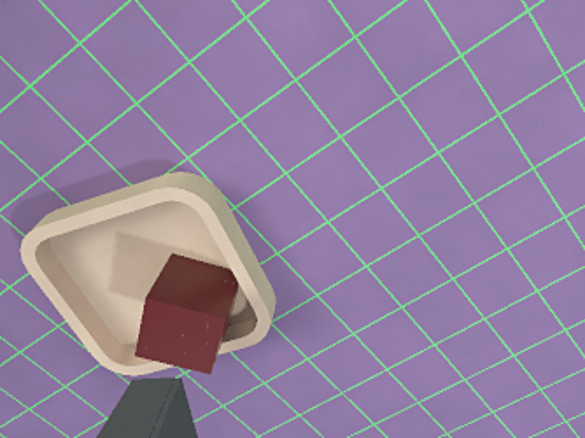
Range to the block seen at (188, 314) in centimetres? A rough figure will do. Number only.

27

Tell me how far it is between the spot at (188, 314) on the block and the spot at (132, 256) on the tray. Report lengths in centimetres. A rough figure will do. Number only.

5

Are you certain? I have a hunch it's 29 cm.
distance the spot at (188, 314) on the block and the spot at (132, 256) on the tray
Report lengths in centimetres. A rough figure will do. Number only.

5

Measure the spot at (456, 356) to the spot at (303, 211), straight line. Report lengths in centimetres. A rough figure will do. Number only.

12

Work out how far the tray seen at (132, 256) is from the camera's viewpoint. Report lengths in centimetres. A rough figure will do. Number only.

30

